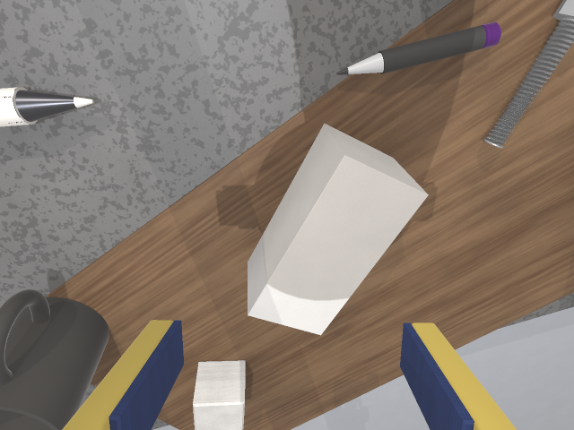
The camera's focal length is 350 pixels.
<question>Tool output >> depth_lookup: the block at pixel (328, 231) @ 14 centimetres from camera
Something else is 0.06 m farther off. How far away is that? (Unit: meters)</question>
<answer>0.2 m</answer>
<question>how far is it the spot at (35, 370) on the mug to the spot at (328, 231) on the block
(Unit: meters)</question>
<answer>around 0.148 m</answer>
